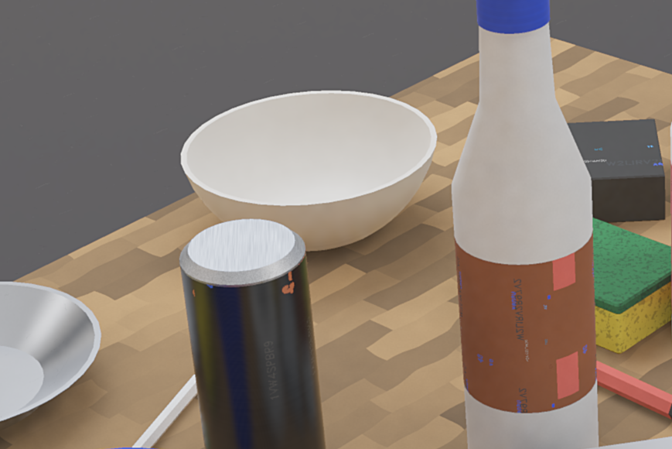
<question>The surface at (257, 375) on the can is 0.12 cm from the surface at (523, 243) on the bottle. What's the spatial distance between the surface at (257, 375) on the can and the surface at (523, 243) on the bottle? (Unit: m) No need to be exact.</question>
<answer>I think there's been a mix-up: it looks like 0.12m, not 0.12 cm.</answer>
